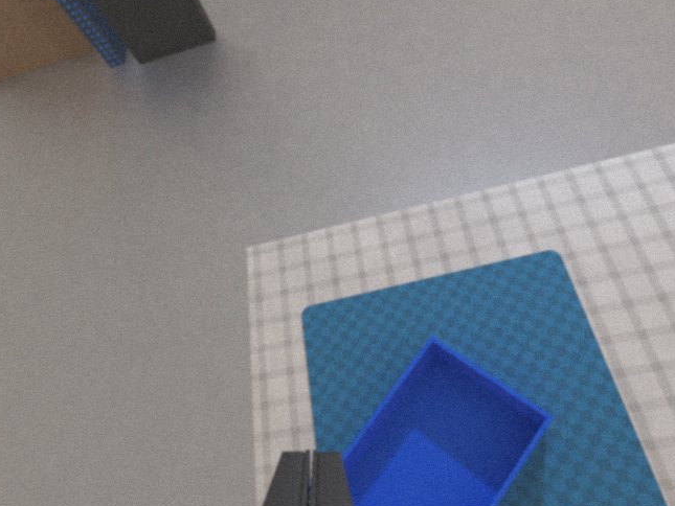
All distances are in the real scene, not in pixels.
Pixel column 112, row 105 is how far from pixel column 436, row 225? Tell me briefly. Approximately 199.3 centimetres.
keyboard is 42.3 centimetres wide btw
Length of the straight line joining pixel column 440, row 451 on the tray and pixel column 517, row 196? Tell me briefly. About 27.4 centimetres, straight-line.
